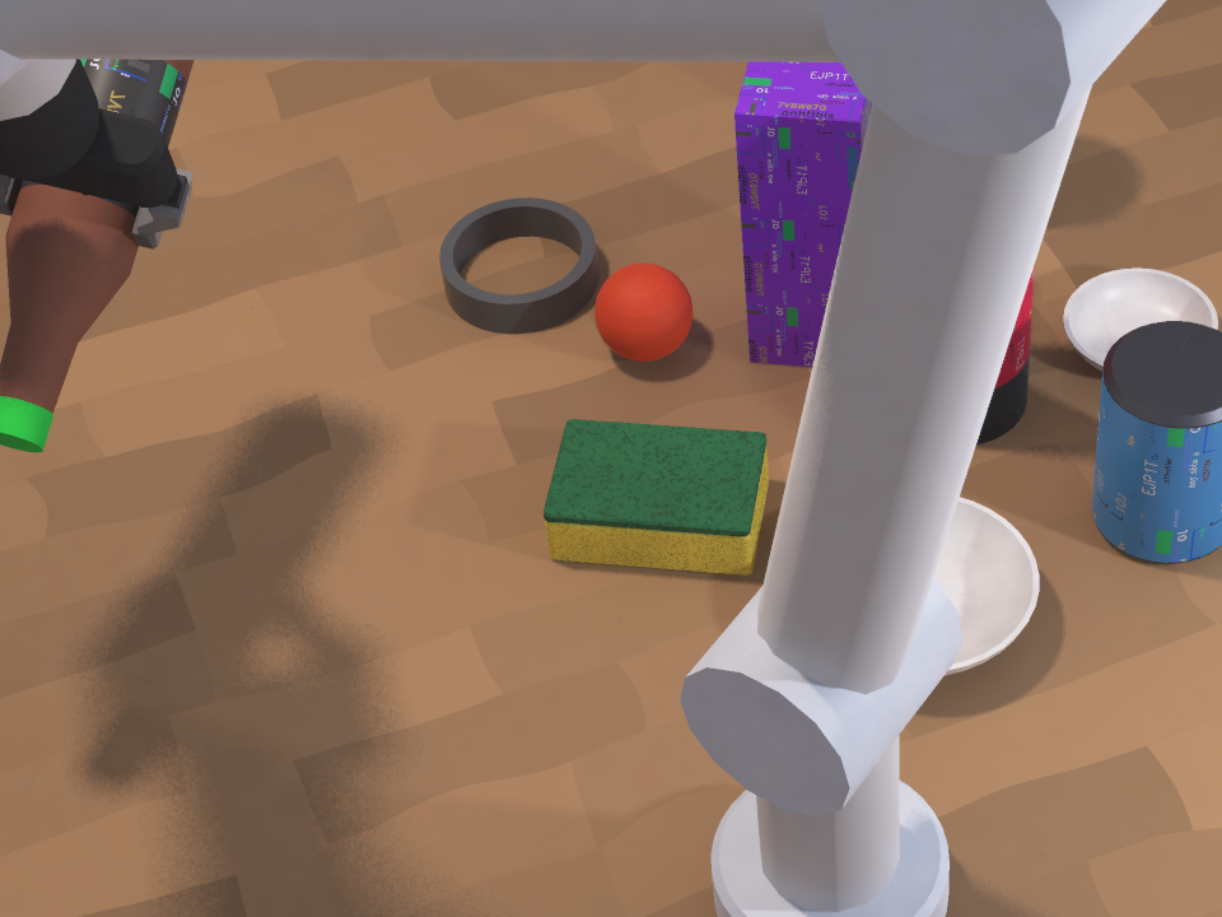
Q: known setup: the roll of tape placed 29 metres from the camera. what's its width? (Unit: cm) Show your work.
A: 29 metres can't be right, so I'll go by the picture.
Depth ≈ 147.9 cm
Edges: (443, 276), (596, 255)
Apparent span = √((596 − 443)² + (276 − 255)²) = 154 px
Focal length ≈ 2550 px
True span = depth × apparent span / focal length = 147.9 × 154 / 2550 = 8.9 cm
